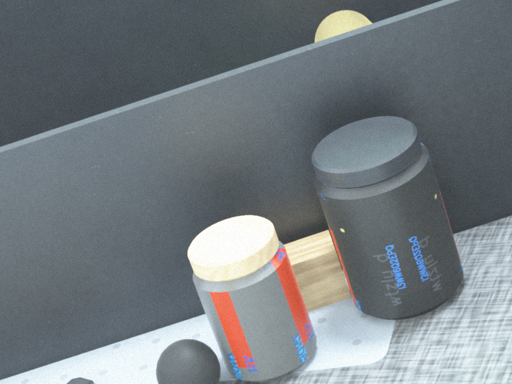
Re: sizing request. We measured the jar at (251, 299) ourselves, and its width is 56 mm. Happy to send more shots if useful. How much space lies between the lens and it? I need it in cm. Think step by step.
Physical span ≈ 5.6 cm (from the question)
Endpoints: (206, 316), (296, 282)
Span in pixels = sqrt((296 - 206)^2 + (316 - 282)^2) = 96 px
Focal length ≈ 1620 px
Depth = focal length * physical span / span in pixels = 1620 * 5.6 / 96 = 94.5 cm
